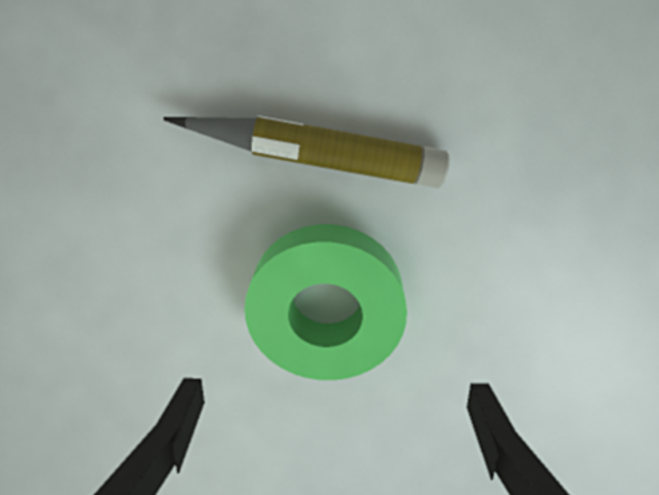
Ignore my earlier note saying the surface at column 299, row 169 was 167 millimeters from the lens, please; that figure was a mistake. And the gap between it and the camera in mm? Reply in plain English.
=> 202 millimeters.
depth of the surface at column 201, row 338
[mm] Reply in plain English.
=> About 238 millimeters from the camera.
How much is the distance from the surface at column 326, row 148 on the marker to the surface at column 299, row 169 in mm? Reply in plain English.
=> Just about 22 millimeters.
